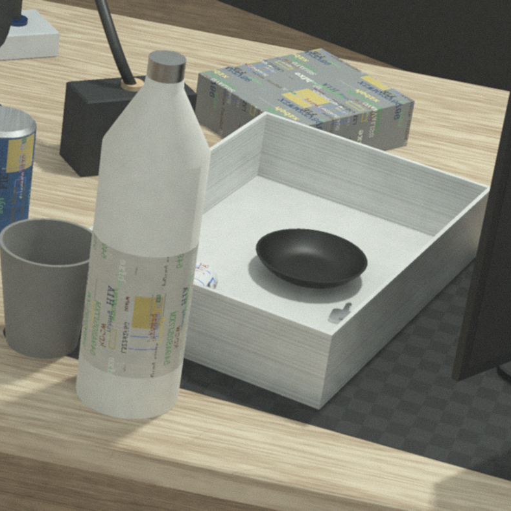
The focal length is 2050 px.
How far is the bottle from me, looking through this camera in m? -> The bottle sits 1.65 m from the camera.
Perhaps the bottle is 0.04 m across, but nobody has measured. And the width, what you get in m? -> The true width of the bottle is 0.09 m.
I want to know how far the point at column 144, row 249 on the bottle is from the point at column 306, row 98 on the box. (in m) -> The vector from the point at column 144, row 249 on the bottle to the point at column 306, row 98 on the box has a length of 0.63 m.
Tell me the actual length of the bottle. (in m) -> The true length of the bottle, not its pixel size, is 0.32 m.
